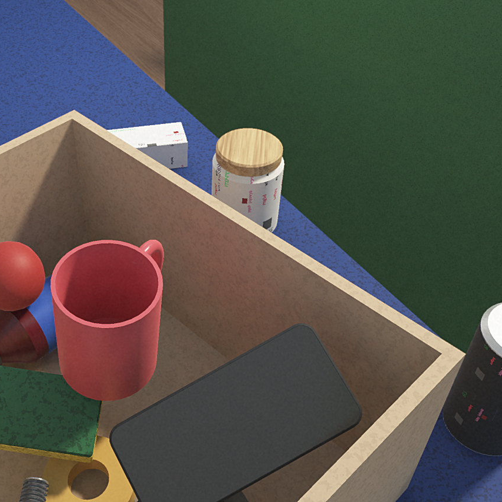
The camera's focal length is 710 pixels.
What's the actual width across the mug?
7.2 cm.
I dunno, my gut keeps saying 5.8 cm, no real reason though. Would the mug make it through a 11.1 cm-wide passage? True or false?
True.
